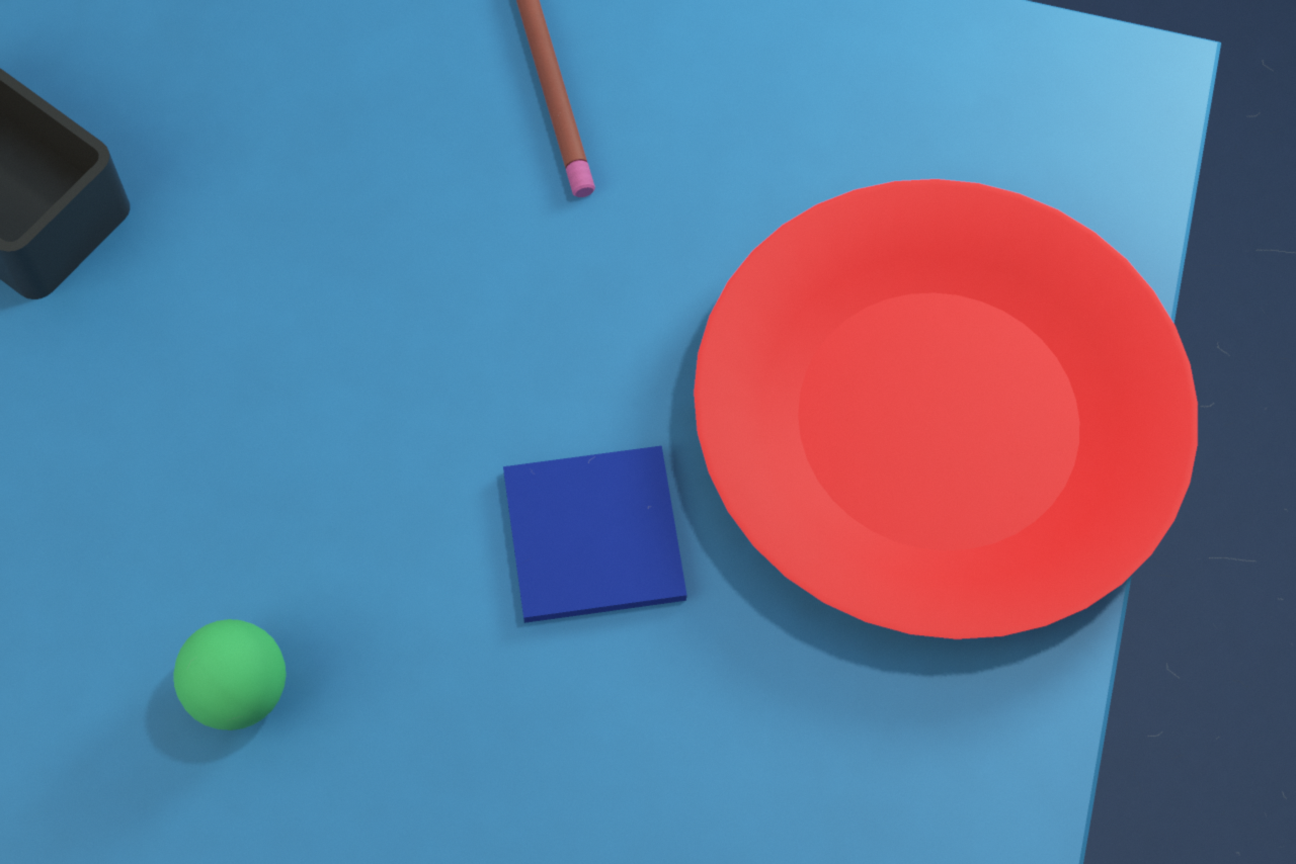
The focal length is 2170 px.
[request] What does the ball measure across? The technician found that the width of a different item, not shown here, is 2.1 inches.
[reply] Roughly 1.6 inches.
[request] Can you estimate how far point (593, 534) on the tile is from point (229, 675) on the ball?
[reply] Roughly 6.2 inches.
